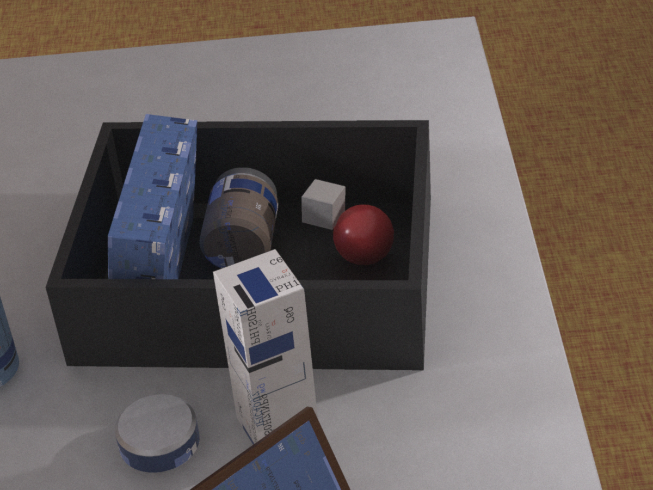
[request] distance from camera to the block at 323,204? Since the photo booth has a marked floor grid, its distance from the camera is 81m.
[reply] 81m can't be right. It looks like about 1.6m.
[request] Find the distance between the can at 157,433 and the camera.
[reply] Roughly 1.42m.
